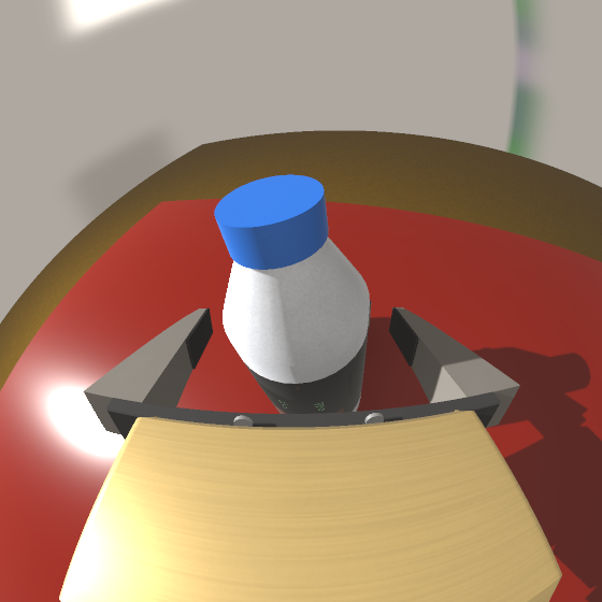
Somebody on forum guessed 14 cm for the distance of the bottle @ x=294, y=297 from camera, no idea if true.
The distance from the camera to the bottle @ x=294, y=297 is 7 cm.
